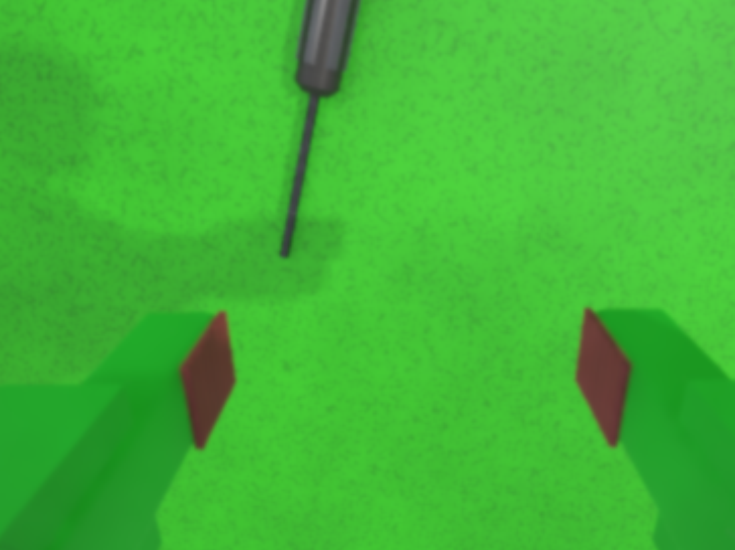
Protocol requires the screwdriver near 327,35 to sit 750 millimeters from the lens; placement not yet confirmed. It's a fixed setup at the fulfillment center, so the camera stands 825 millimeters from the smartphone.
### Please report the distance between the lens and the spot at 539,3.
About 180 millimeters.

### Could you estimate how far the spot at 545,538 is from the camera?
About 266 millimeters.

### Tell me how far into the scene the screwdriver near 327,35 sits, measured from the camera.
About 175 millimeters.

